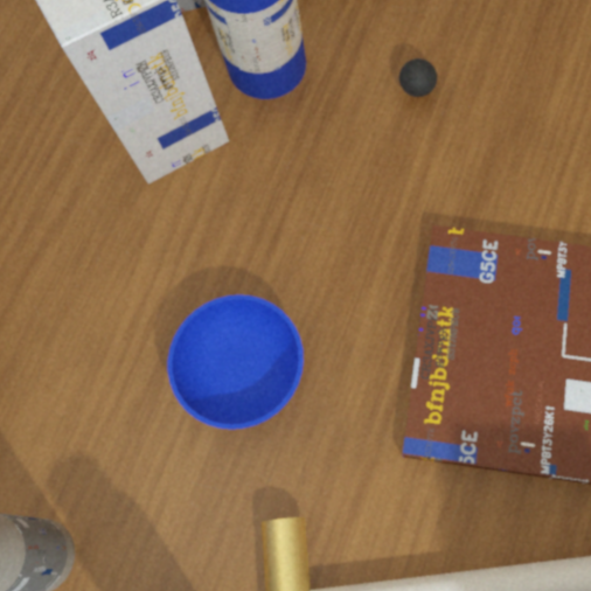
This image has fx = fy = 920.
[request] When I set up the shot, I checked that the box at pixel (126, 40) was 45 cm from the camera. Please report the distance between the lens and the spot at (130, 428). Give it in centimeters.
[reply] The spot at (130, 428) has a depth from the camera of 55.2 cm.
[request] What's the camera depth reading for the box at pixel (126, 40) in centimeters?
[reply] The box at pixel (126, 40) is at a depth of 45 cm.
